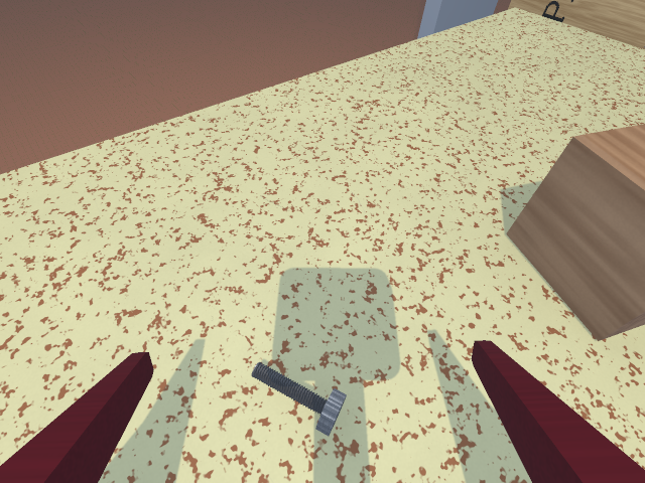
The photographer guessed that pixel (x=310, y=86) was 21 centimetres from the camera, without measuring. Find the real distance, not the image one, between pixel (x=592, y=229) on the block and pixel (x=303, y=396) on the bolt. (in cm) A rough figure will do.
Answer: 11 centimetres.
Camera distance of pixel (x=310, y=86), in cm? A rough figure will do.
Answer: 24 centimetres.
